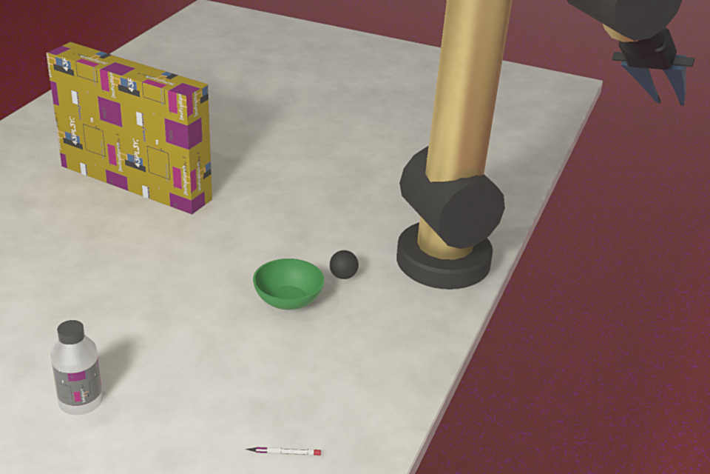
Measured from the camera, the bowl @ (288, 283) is 55.6 inches away.
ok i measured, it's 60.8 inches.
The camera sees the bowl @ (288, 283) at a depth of 60.8 inches.
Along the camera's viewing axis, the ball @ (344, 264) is 60.7 inches out.
